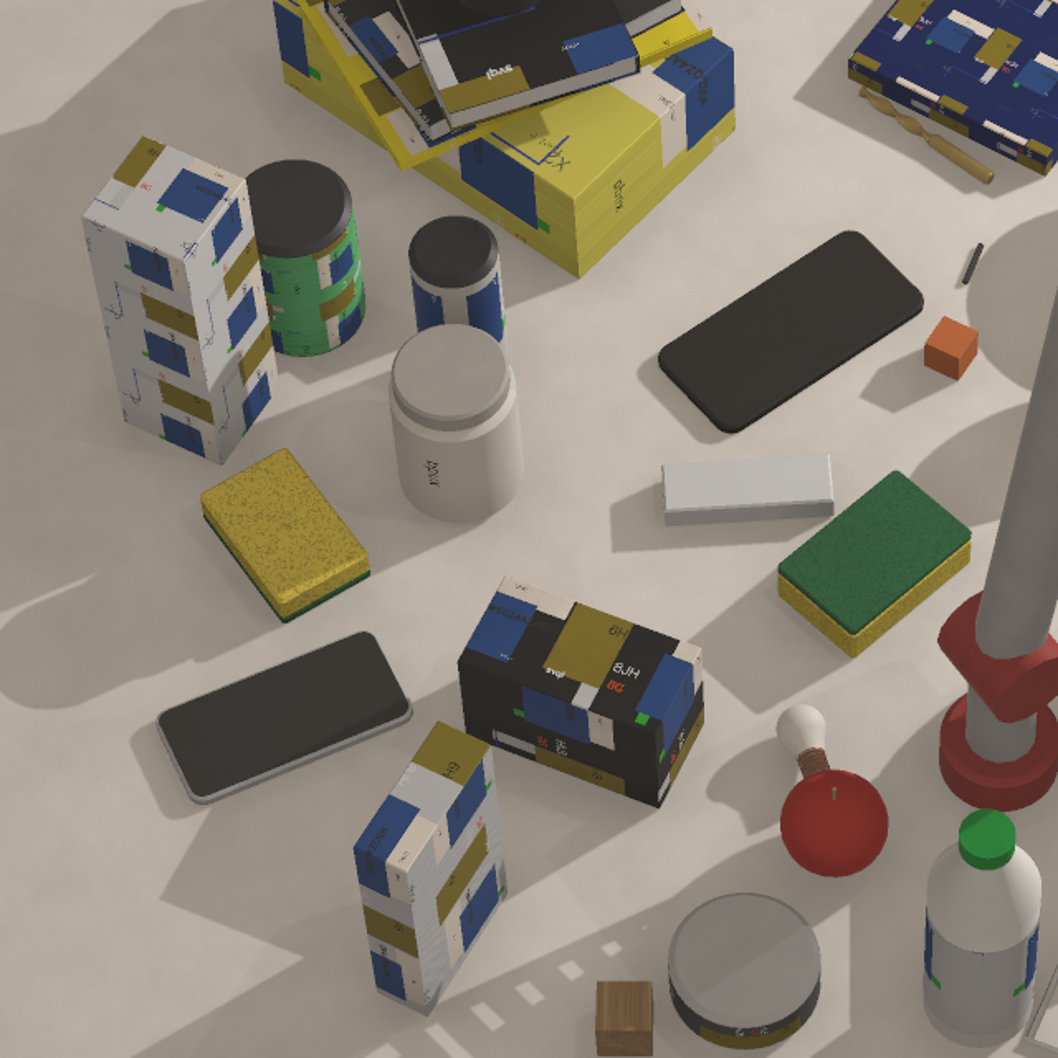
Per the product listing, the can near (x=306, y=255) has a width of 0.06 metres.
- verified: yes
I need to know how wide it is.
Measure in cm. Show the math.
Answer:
Real size: about 6.0 cm (as stated)
Answer: 6.0 cm
